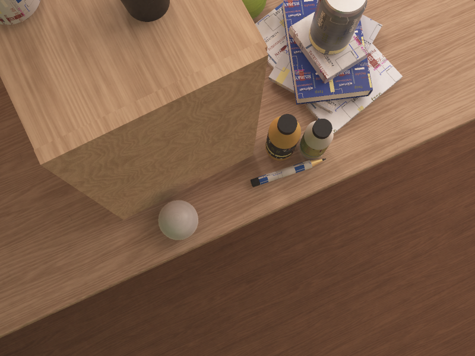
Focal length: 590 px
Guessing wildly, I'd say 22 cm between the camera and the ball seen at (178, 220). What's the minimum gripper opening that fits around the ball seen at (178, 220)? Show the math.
Depth: about 97.1 cm
Edges: (158, 220), (198, 220)
Size in the image = 198 - 158 = 40 px
True size = depth * size in the image / focal length = 97.1 * 40 / 590 = 6.6 cm
